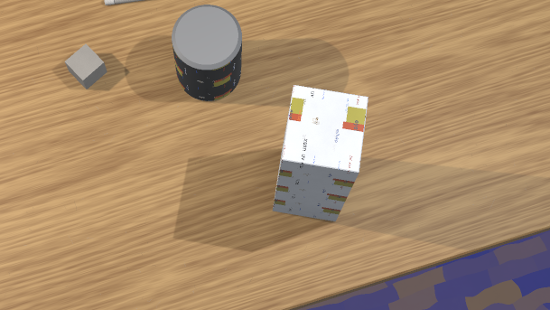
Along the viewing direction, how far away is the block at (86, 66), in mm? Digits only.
1099
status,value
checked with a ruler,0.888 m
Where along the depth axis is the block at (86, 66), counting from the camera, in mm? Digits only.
888
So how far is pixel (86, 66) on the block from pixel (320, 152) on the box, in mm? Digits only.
271
